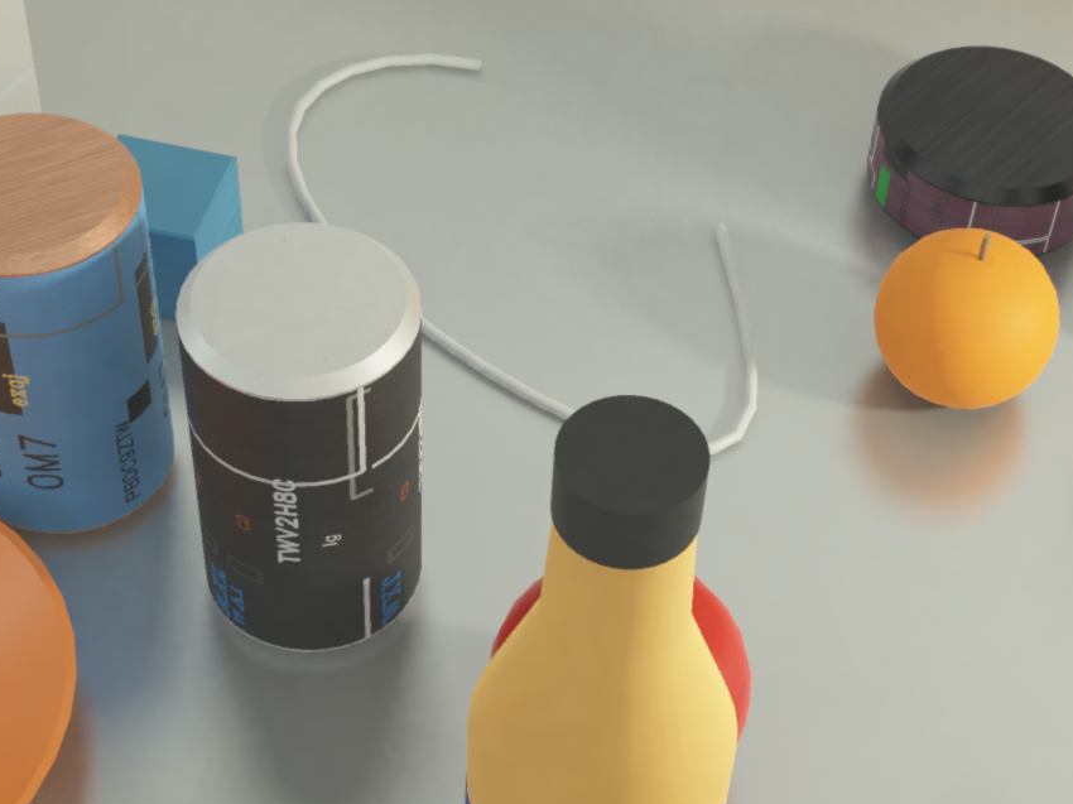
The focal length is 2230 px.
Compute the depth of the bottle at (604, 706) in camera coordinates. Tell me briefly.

46 cm.

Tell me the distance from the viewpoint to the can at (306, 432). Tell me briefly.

59.2 cm, roughly.

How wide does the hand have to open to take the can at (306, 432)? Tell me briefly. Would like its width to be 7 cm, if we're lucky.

Around 6.4 cm, I'd say.

